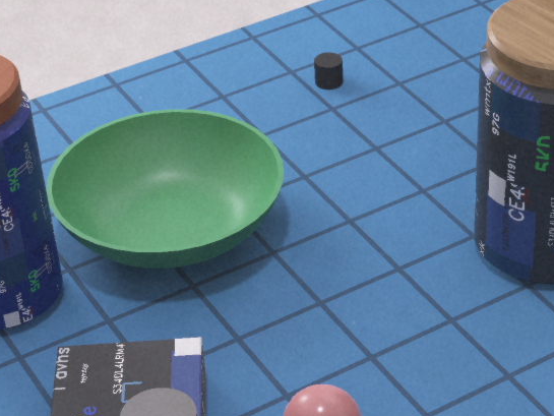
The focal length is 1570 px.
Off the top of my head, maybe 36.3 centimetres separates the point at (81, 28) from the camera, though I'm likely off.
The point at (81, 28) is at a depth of 267.8 centimetres.
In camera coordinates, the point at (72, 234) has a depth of 85.6 centimetres.
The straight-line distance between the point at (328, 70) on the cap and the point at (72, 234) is 22.9 centimetres.
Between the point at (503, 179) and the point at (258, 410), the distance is 17.5 centimetres.
